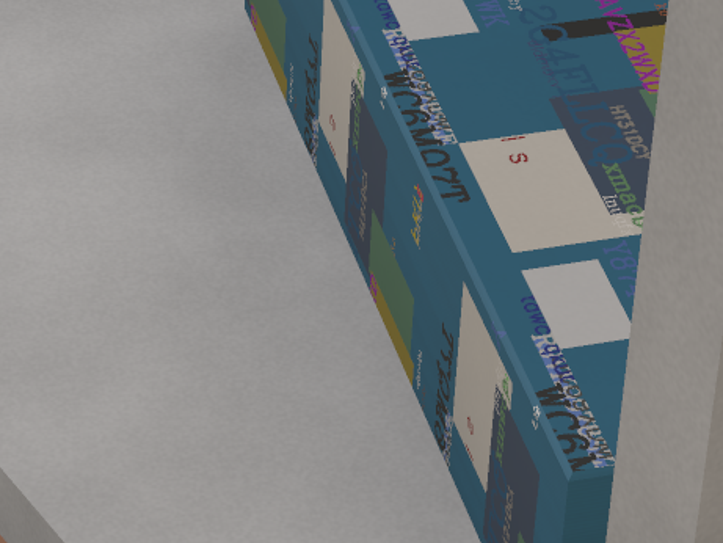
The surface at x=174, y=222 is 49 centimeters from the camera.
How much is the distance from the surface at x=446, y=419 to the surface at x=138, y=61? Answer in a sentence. A straight line from the surface at x=446, y=419 to the surface at x=138, y=61 would be 9 centimeters long.
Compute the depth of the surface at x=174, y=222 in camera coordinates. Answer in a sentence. In camera coordinates, the surface at x=174, y=222 has a depth of 49 centimeters.
